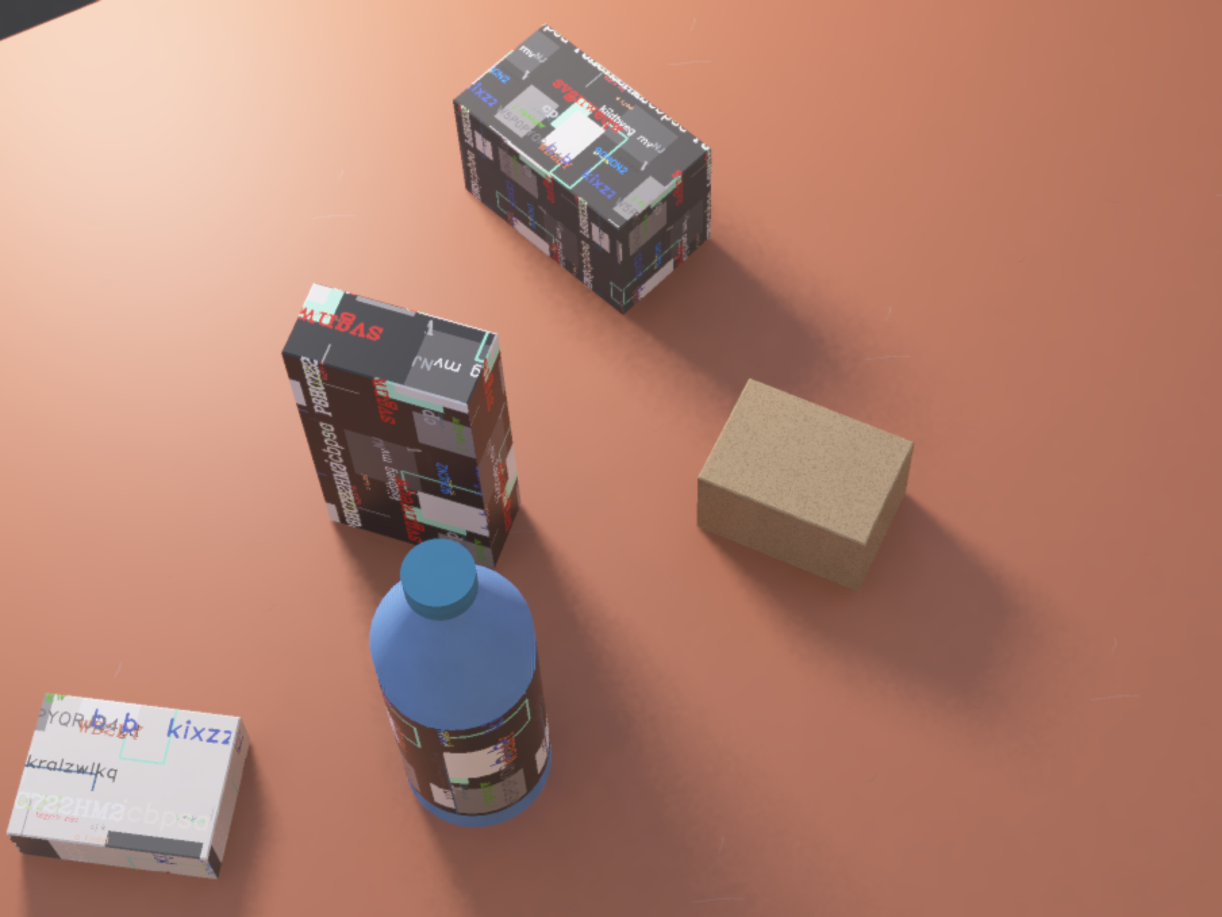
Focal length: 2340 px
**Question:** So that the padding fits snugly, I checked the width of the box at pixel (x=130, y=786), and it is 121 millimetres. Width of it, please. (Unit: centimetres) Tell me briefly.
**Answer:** It's 12.1 cm.

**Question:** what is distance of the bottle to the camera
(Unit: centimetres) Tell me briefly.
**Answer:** It's 117.8 cm away.

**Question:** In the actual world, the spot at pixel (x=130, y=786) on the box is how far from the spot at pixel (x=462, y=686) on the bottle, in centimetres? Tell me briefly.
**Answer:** Straight line: 24.9 cm.

